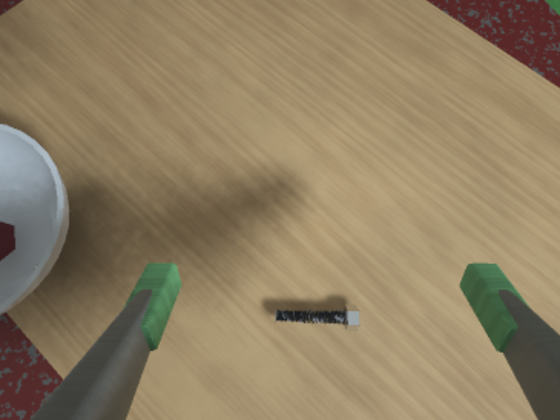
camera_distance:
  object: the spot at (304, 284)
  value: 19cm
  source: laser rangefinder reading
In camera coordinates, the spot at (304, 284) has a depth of 19cm.
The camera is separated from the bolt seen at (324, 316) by 17.6cm.
